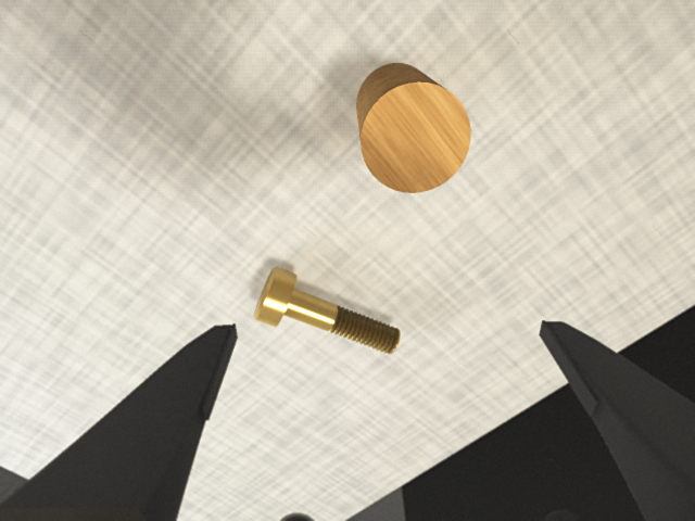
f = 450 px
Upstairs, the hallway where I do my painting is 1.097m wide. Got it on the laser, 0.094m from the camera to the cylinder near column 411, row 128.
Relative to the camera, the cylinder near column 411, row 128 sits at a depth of 0.094m.
